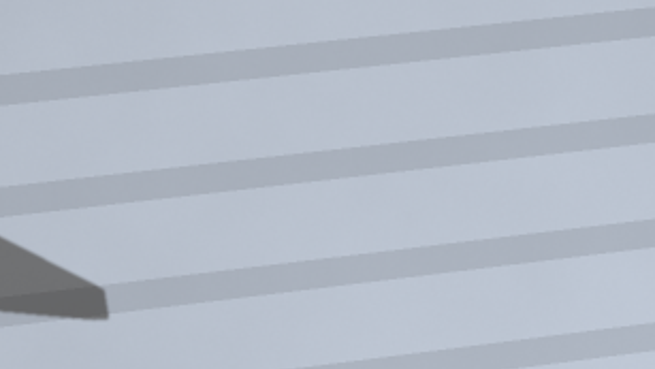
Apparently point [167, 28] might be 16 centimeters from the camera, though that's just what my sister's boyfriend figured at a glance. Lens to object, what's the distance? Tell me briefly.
Seen from the camera, point [167, 28] lies at a depth of 19.4 centimeters.

